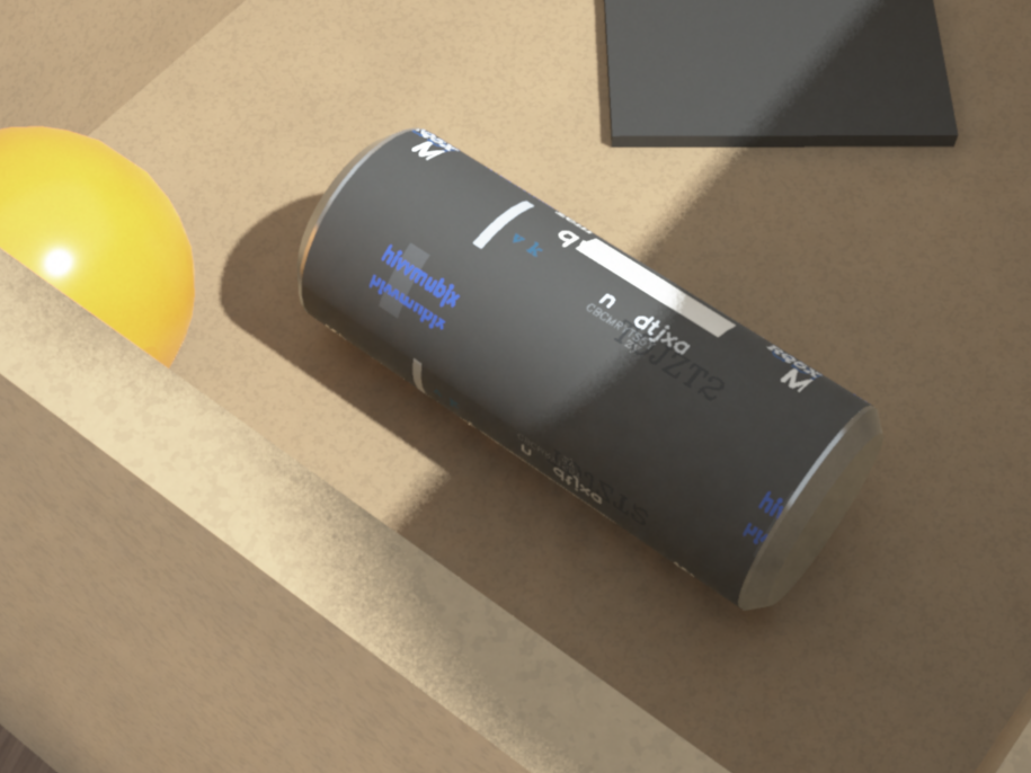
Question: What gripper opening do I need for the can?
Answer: ~2 inches.

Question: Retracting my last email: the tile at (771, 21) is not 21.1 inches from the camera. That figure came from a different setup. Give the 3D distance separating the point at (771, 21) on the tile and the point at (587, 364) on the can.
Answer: ~6.3 inches.

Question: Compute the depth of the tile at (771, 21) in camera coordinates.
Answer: ~19.5 inches.

